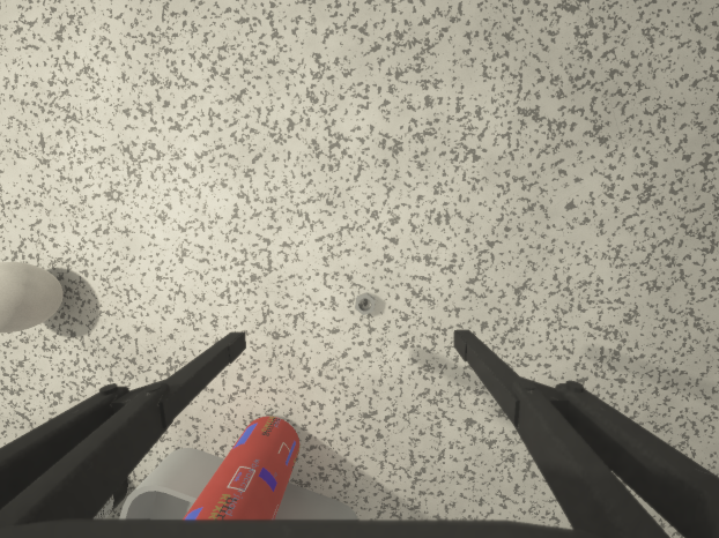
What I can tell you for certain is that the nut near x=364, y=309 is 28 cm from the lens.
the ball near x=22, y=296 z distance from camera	25 cm.
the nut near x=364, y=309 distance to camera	28 cm.
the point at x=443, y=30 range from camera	26 cm.
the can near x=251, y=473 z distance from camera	23 cm.
